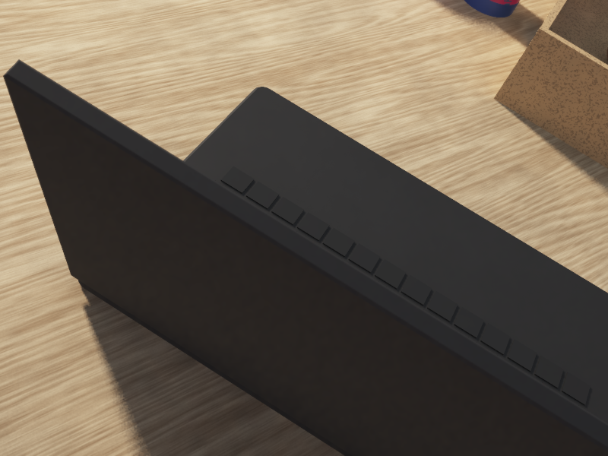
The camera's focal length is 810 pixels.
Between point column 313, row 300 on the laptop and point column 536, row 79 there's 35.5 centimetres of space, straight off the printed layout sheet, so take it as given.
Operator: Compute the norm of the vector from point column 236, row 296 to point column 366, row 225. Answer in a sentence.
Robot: The Euclidean distance from point column 236, row 296 to point column 366, row 225 measures 17.8 centimetres.
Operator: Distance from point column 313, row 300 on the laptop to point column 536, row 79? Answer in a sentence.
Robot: The segment joining point column 313, row 300 on the laptop and point column 536, row 79 has a length of 35.5 centimetres.
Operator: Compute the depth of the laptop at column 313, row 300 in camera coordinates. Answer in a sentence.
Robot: The distance between the lens and the laptop at column 313, row 300 is 21.8 centimetres.
